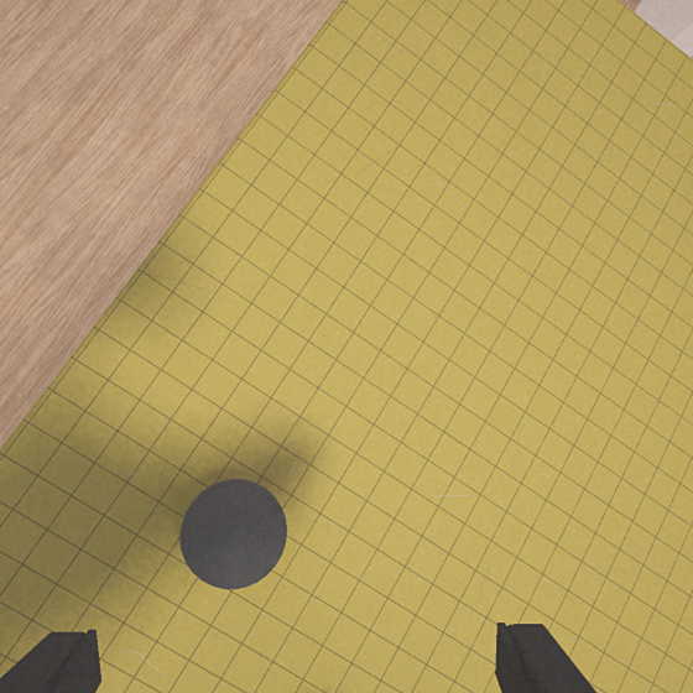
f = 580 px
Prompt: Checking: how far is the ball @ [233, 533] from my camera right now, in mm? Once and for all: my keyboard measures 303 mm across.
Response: 215 millimeters

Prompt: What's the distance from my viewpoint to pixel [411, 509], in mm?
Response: 275 millimeters

